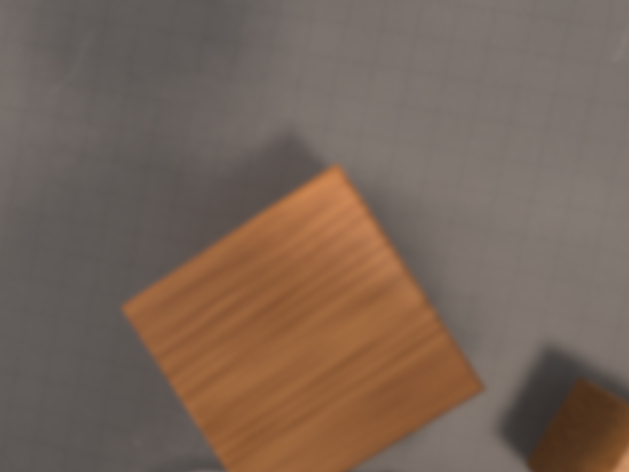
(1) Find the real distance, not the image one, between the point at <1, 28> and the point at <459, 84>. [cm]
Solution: 12.6 centimeters
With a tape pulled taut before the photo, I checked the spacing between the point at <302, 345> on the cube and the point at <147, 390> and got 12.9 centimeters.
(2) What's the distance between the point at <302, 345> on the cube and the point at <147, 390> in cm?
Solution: 12.9 centimeters
